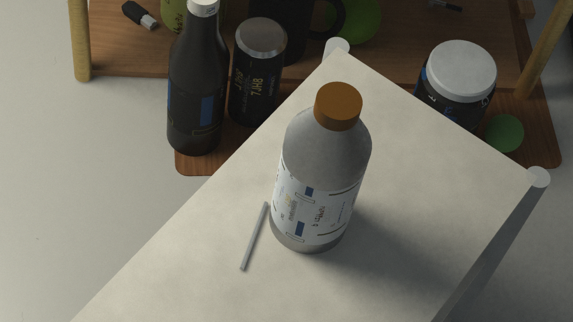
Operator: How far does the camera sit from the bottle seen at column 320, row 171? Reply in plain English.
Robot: The bottle seen at column 320, row 171 has a depth from the camera of 69.3 centimetres.
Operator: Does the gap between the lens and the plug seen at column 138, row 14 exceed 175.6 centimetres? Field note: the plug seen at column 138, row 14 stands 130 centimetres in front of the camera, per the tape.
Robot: Nope
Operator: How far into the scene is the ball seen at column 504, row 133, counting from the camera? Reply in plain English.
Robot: The ball seen at column 504, row 133 sits 124.4 centimetres from the camera.
